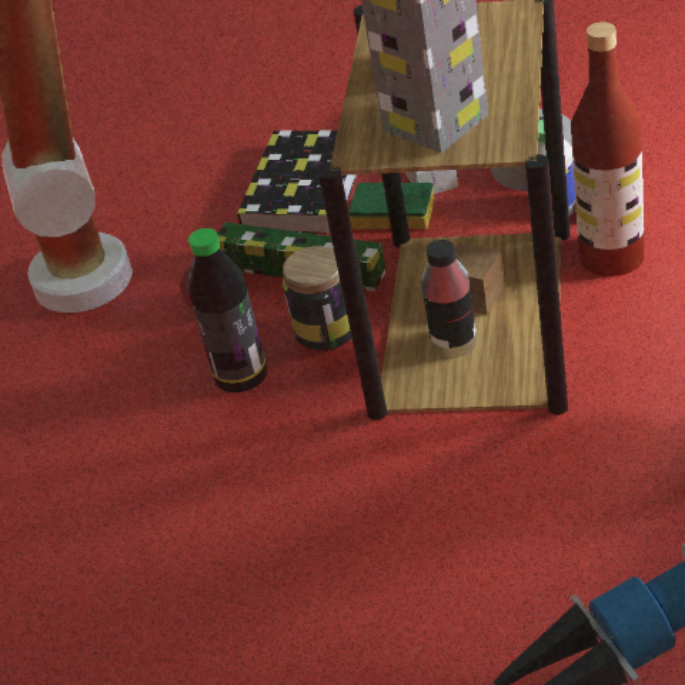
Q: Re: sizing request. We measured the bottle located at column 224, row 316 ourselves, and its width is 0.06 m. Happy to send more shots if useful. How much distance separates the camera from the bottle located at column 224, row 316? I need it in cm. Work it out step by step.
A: Actual span = 6.0 cm (from the question)
Edge pixels: (195, 318), (249, 302)
Span in pixels = √((249 − 195)² + (318 − 302)²) = 56 px
Focal length ≈ 1510 px
Distance from the camera = focal length × actual span ÷ span in pixels = 1510 × 6.0 ÷ 56 = 161.8 cm
